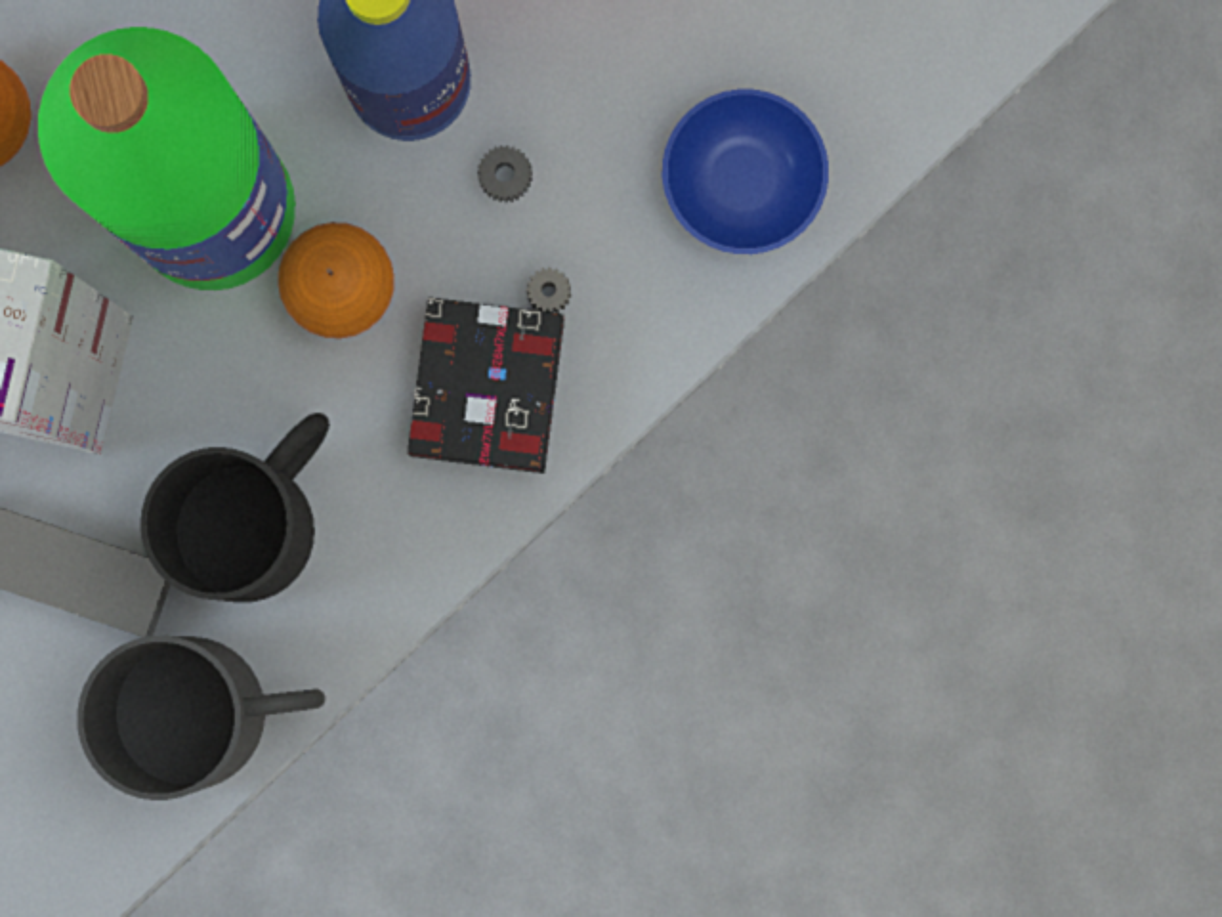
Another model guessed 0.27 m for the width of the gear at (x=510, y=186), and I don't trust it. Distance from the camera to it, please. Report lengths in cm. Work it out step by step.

Real size ≈ 2.8 cm
Edge pixels: (478, 173), (531, 173)
Apparent size = 531 - 478 = 53 px
Focal length ≈ 2810 px
Depth = focal length · real size / apparent size = 2810 · 2.8 / 53 = 148.5 cm
